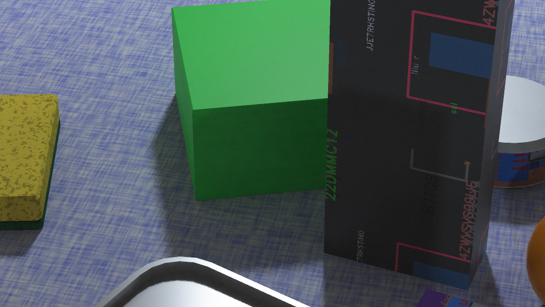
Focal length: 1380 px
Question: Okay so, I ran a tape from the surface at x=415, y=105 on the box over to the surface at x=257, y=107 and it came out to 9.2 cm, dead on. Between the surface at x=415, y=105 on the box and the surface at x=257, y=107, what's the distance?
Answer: You said it's 9.2 cm.

